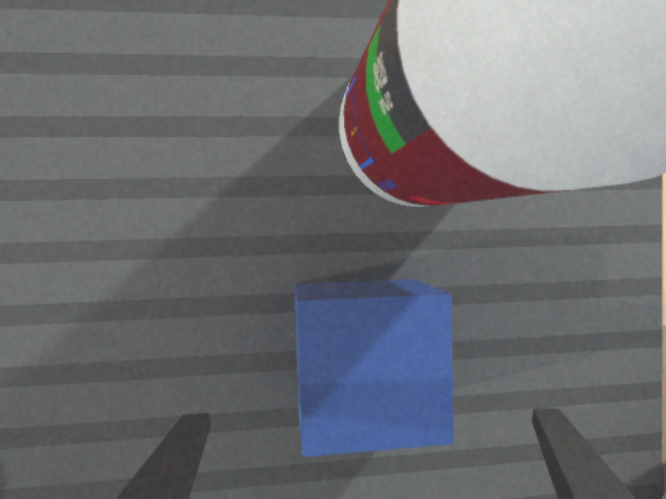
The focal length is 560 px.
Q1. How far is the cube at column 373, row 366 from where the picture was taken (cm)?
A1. around 15.1 cm

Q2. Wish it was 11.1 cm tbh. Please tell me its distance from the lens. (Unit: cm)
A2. around 15.1 cm

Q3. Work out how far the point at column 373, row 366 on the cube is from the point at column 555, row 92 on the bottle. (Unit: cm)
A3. around 10 cm

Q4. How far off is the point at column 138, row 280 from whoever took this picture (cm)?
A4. around 18.6 cm

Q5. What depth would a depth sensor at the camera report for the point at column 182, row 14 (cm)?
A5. around 18.3 cm

